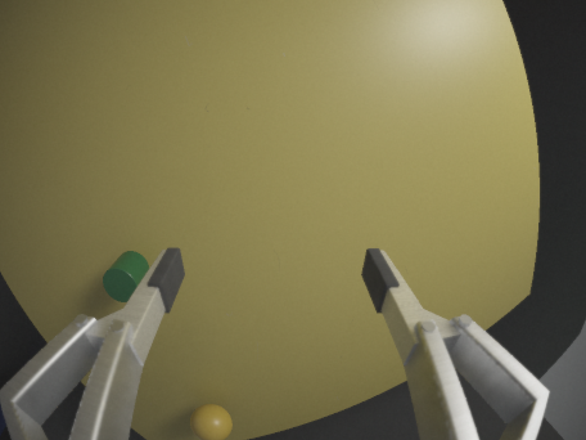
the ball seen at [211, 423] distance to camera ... 0.2 m
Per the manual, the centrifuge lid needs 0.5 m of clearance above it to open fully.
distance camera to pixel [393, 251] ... 0.21 m
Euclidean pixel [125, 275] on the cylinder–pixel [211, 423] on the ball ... 0.17 m
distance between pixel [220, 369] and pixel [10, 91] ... 0.3 m
